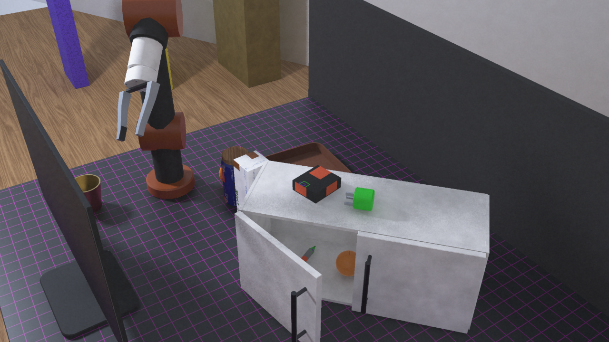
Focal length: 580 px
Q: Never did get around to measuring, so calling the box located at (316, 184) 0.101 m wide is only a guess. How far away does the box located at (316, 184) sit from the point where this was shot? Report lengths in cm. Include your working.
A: Actual size ≈ 8.7 cm
Edge pixels: (300, 194), (333, 173)
Size in the image = sqrt((333 - 300)^2 + (194 - 173)^2) = 39 px
Distance = focal length * actual size / size in the image = 580 * 8.7 / 39 = 129.4 cm
